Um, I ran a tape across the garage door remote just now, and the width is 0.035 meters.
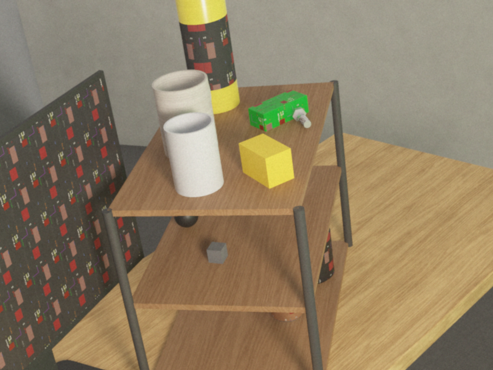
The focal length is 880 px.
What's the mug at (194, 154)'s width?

0.066 meters

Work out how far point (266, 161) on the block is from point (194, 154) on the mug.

0.094 meters

